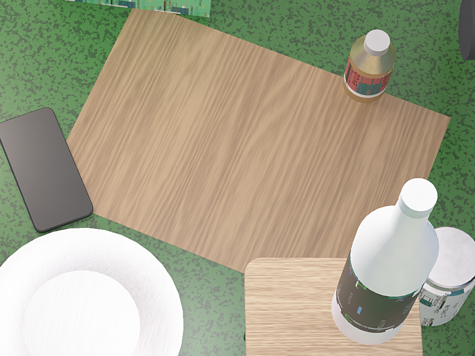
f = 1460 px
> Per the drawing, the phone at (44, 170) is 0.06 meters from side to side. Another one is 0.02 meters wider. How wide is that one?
0.08 meters
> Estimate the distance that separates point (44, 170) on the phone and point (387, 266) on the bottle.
0.49 meters
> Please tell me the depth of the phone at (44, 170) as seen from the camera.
1.42 meters
